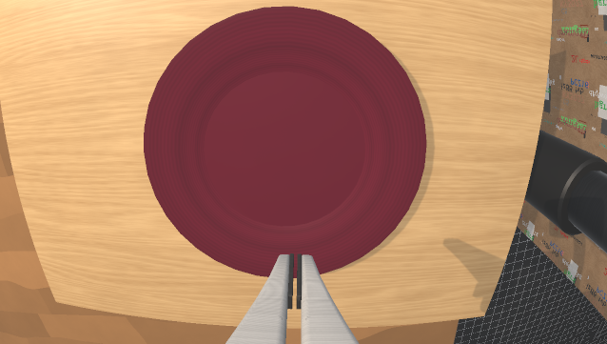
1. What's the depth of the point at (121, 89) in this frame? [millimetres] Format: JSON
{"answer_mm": 257}
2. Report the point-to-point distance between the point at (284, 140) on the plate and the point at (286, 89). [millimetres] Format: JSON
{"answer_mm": 41}
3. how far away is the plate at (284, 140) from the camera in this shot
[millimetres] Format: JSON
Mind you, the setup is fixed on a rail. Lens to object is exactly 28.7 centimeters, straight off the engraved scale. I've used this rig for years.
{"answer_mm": 287}
